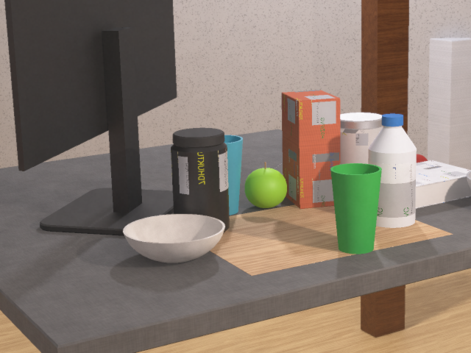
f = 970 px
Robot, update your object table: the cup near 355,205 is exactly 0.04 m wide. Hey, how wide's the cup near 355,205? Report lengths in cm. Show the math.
True size = 4.0 cm (as stated)
Answer: 4.0 cm
